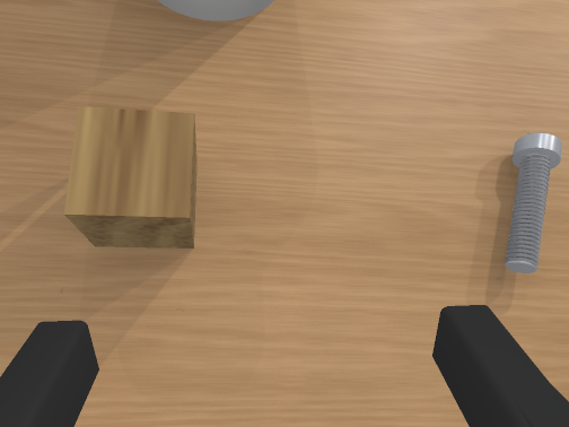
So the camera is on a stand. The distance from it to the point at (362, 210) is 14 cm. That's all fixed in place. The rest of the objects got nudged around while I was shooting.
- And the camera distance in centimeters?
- 14 cm.
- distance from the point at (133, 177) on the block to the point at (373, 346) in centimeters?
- 8.2 cm.
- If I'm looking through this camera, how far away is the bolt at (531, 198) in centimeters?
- 14 cm.
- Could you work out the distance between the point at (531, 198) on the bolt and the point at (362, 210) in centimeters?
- 5.3 cm.
